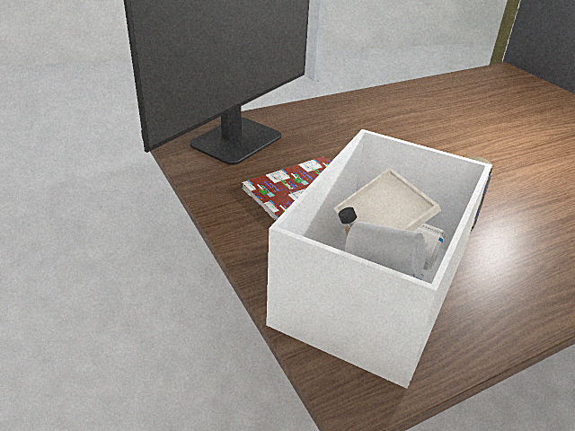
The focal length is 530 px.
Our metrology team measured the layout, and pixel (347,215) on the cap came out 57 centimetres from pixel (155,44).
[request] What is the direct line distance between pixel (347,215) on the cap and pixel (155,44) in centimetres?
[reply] The stated value is 57 cm.
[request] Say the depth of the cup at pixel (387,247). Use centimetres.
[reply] 78.9 cm from the camera.
